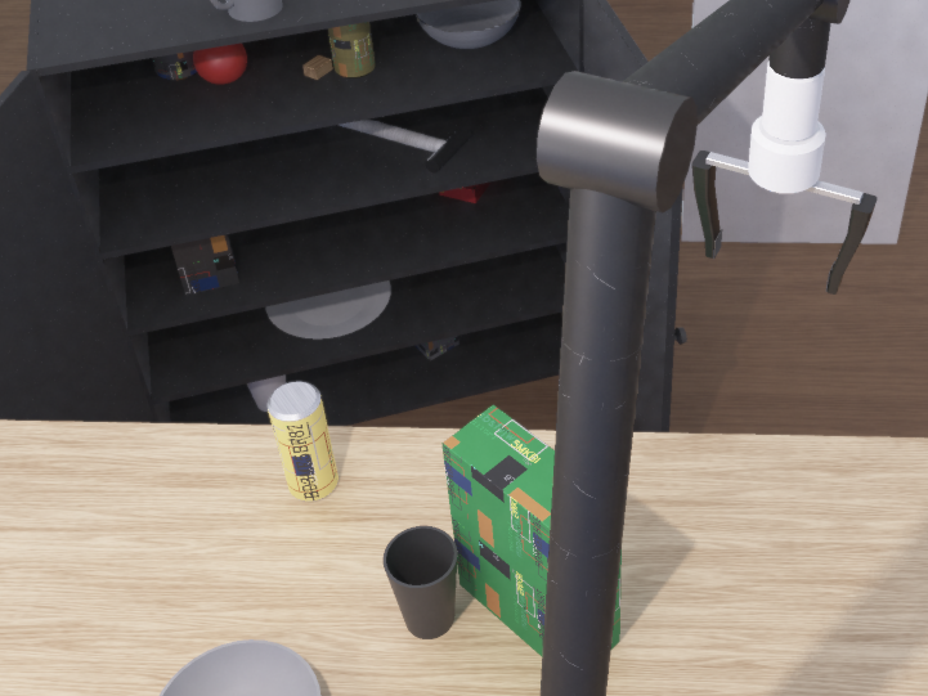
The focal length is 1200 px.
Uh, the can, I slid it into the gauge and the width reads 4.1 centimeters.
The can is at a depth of 97.8 centimeters.
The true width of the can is 4.1 centimeters.
